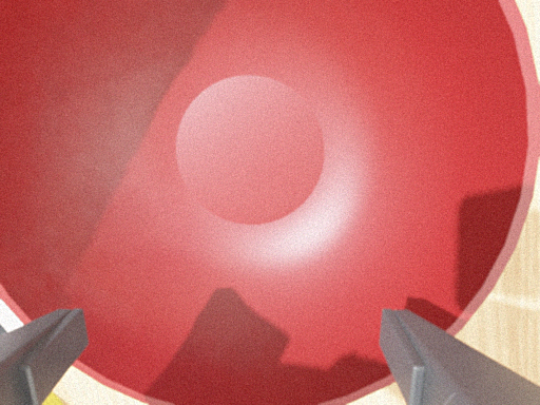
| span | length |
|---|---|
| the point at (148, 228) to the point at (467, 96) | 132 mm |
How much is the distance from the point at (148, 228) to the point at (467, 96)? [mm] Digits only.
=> 132
